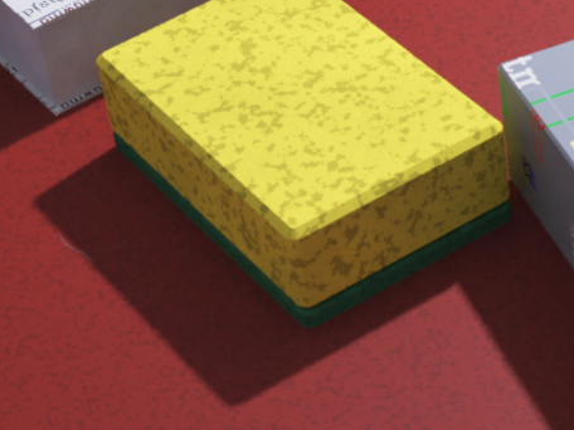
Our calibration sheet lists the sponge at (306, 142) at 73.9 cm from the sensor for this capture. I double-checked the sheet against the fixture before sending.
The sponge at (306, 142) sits 73.9 cm from the camera.
